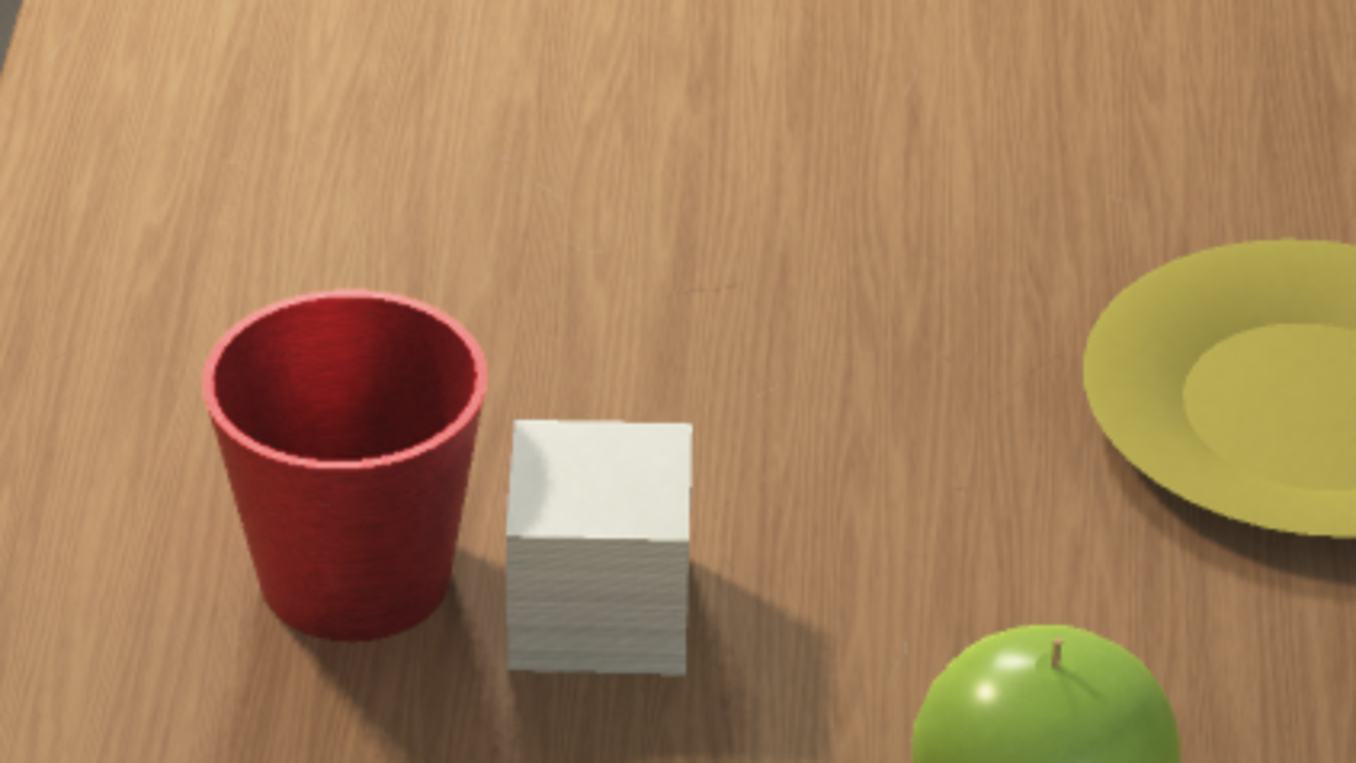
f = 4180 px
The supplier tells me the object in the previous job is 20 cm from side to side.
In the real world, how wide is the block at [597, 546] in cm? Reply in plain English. For the block at [597, 546], the width is 6 cm.
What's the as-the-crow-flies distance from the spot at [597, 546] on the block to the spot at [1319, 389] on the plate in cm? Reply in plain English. From the spot at [597, 546] on the block to the spot at [1319, 389] on the plate it is 29 cm.
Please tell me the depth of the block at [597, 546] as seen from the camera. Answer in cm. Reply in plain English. The range from the camera to the block at [597, 546] is 130 cm.
